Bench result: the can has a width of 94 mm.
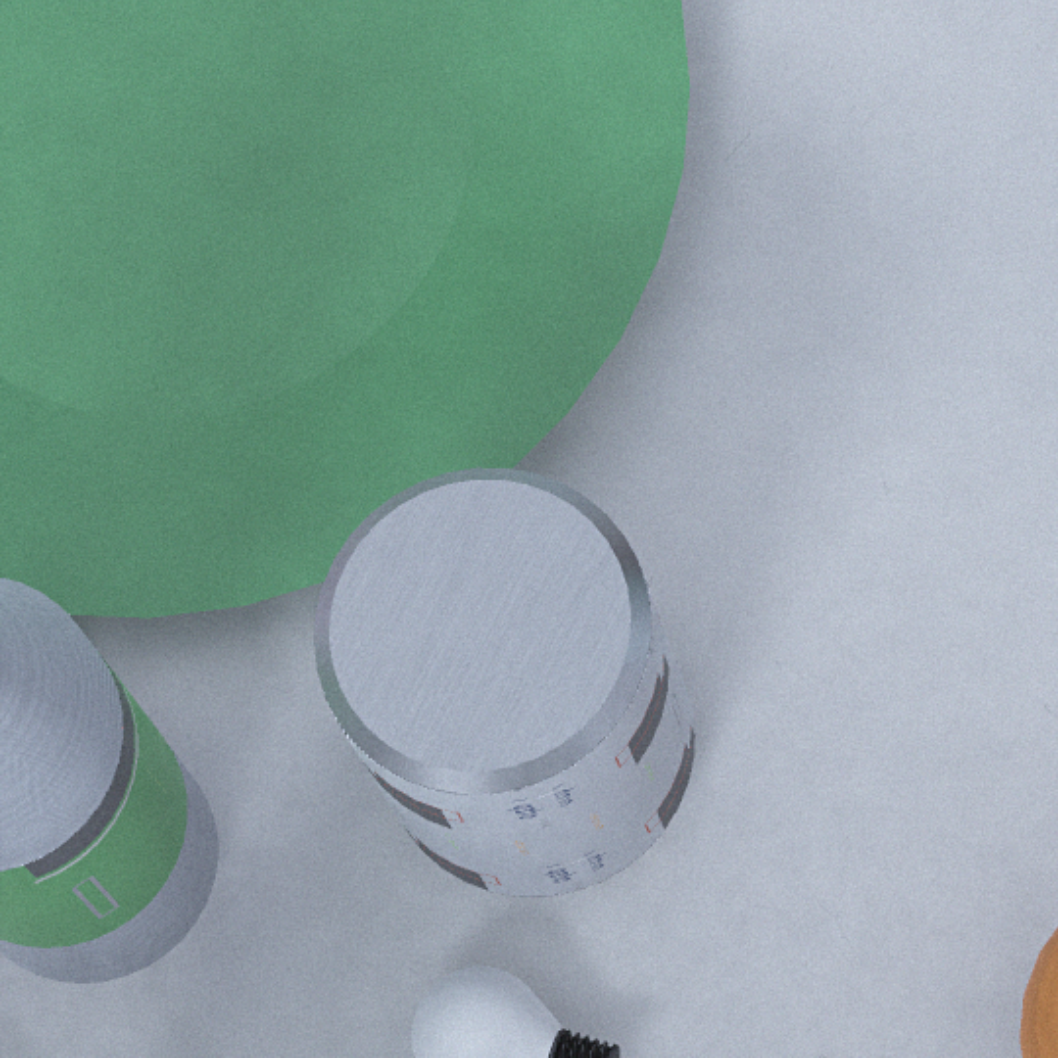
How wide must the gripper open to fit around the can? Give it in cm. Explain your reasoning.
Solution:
True size ≈ 9.4 cm (given)
No estimate is needed, so the answer is 9.4 cm.
